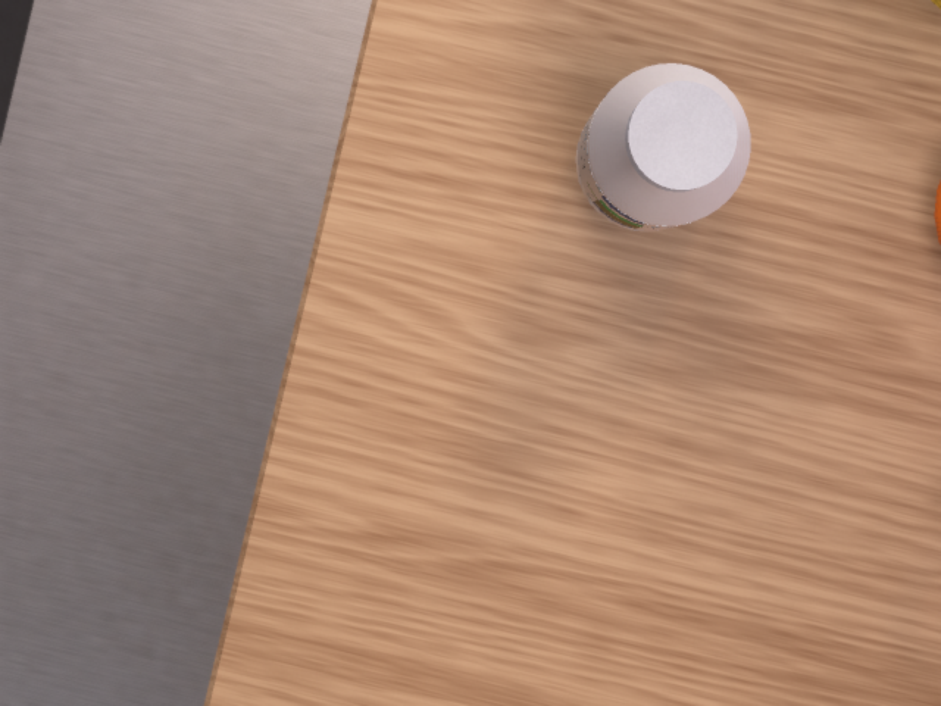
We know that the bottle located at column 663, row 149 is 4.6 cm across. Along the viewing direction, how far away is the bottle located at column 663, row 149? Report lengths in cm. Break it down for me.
Real span = 4.6 cm (your figure)
Endpoints: (607, 94), (719, 206)
Span in pixels = √((719 - 607)² + (206 - 94)²) = 158 px
Focal length ≈ 2110 px
Depth = focal length × real span / span in pixels = 2110 × 4.6 / 158 = 61.4 cm
